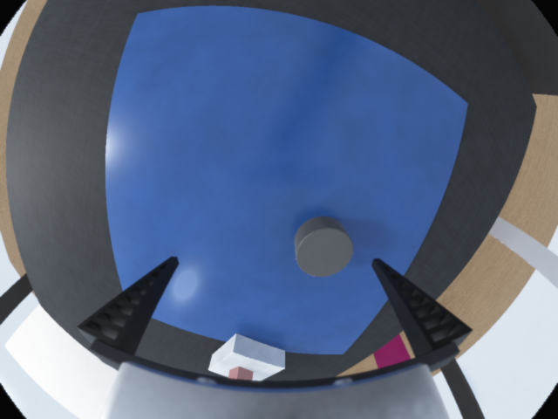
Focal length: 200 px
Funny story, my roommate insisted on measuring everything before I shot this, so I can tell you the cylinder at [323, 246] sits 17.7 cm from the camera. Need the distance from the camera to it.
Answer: It's 17.7 cm.
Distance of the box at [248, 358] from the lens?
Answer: Depth: 23.9 cm.
